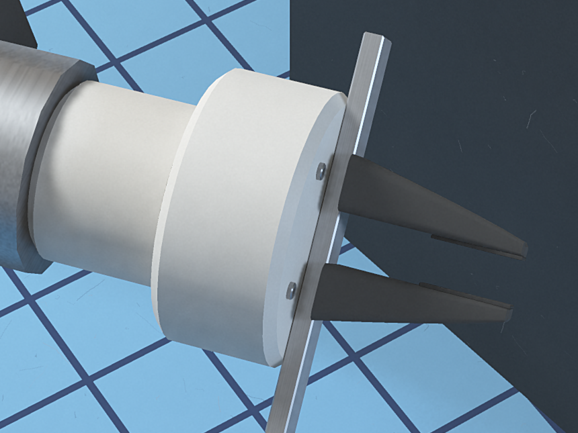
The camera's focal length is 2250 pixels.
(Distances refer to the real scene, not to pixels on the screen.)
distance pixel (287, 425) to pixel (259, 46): 42.4 cm
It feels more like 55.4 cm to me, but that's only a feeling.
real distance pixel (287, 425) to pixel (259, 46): 42.4 cm
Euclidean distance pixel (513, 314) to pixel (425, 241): 5 cm
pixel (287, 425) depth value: 63.5 cm
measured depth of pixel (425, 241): 91 cm
